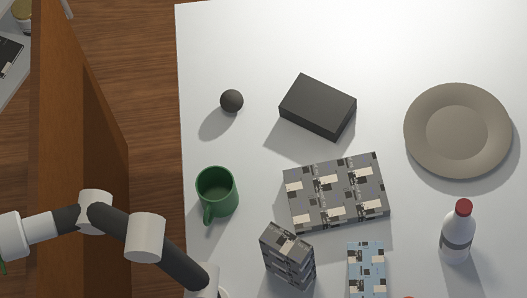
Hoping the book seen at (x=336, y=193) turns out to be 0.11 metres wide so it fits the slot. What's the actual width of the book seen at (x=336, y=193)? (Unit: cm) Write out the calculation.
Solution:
Depth ≈ 203.0 cm
Edge pixels: (289, 203), (383, 183)
Size in the image = √((383 − 289)² + (203 − 183)²) = 96 px
Focal length ≈ 1020 px
Physical size = depth × size in the image ÷ focal length = 203.0 × 96 ÷ 1020 = 19.1 cm
